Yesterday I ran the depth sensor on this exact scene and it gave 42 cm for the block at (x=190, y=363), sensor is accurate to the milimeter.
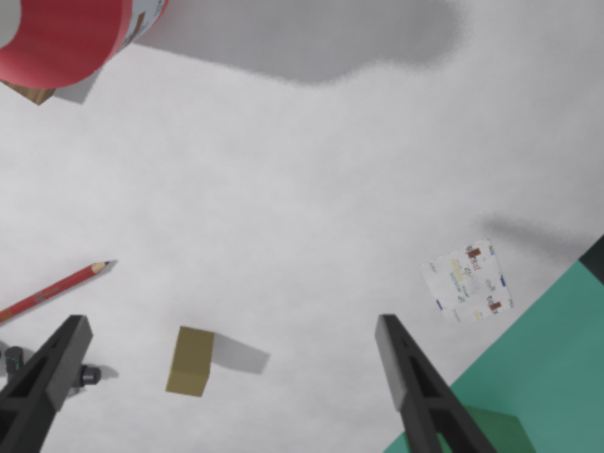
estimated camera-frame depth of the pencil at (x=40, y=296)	39.8 cm
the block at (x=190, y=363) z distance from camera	42 cm
